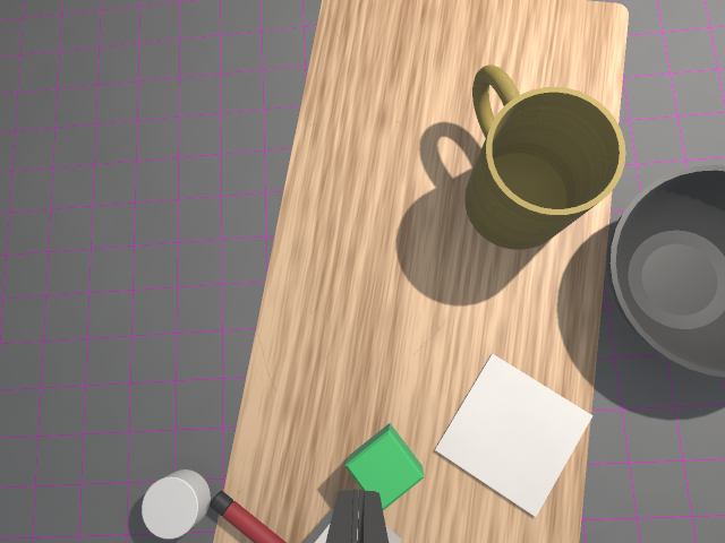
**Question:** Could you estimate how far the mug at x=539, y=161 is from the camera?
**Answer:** Approx. 0.323 m

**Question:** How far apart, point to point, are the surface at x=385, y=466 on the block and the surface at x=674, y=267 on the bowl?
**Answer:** Approx. 0.217 m

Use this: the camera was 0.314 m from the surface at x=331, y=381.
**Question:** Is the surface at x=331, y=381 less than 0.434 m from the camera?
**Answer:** Yes

